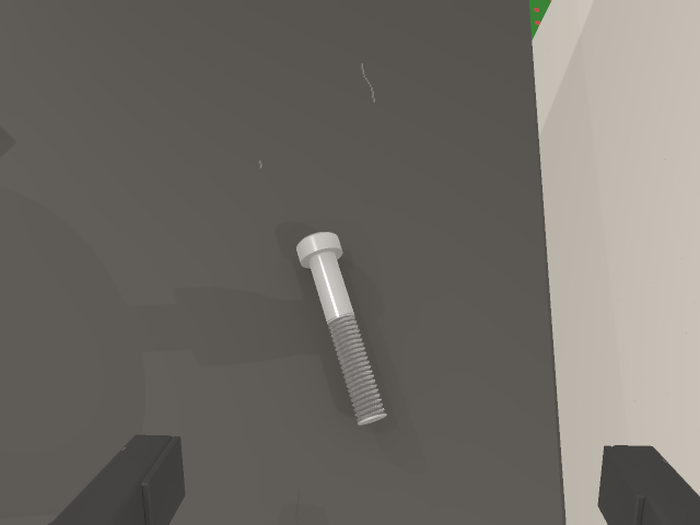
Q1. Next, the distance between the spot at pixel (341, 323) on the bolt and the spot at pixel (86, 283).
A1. 9 cm

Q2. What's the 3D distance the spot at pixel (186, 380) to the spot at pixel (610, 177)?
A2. 76 cm

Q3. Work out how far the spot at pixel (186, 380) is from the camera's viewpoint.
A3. 19.3 cm

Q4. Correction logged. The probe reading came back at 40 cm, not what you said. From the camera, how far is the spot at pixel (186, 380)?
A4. 40 cm

